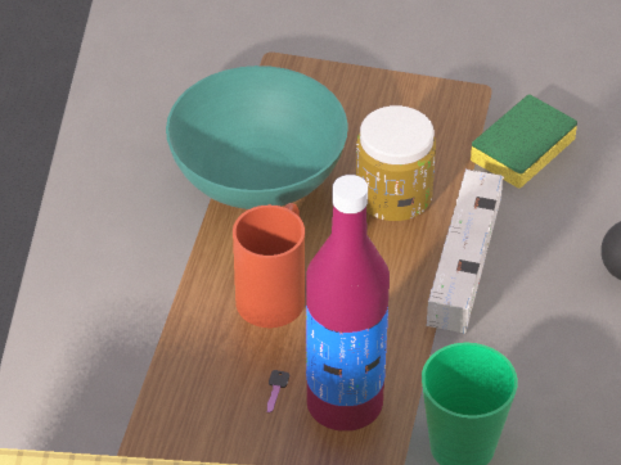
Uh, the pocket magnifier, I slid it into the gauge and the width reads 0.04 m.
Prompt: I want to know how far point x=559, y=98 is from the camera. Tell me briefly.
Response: Maybe 2.12 m.

